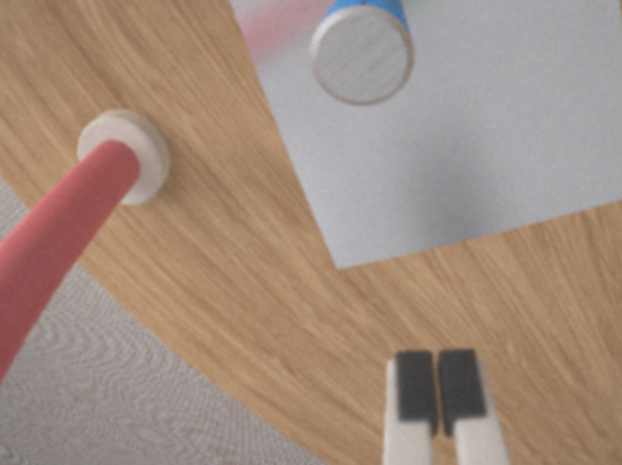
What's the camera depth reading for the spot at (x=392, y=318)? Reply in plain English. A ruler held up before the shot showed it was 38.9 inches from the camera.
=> 38.9 inches.
